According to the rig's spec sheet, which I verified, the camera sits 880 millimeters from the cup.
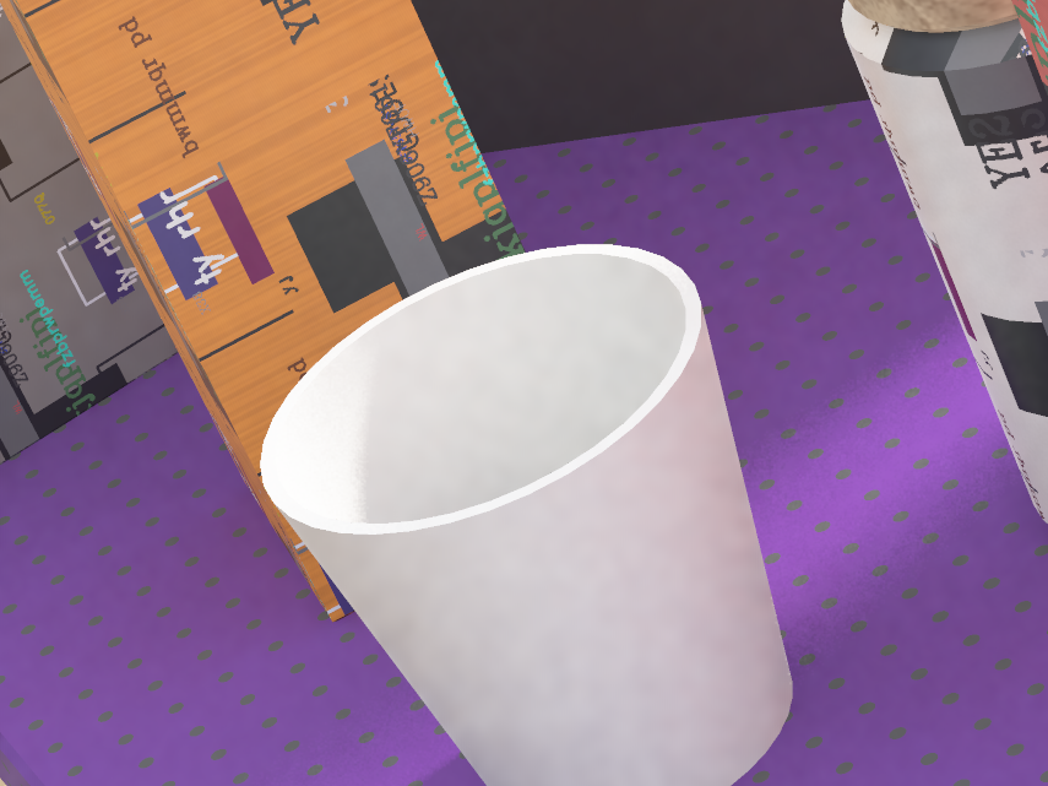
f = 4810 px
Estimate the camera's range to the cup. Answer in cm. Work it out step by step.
Distance from the camera = 88.0 cm, as given
No estimate is needed, so the answer is 88.0 cm.
